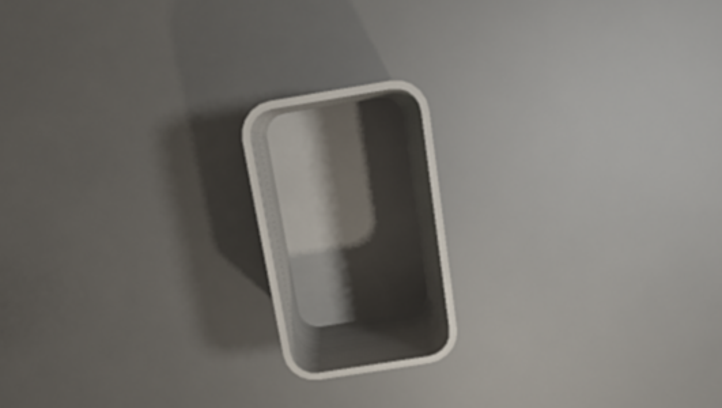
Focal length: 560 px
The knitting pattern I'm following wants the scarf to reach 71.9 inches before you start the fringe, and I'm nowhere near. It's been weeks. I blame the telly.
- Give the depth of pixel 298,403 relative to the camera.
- Pixel 298,403 has a depth from the camera of 15.3 inches.
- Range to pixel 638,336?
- In camera coordinates, pixel 638,336 has a depth of 15.5 inches.
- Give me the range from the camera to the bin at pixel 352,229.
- The bin at pixel 352,229 has a depth from the camera of 14.6 inches.
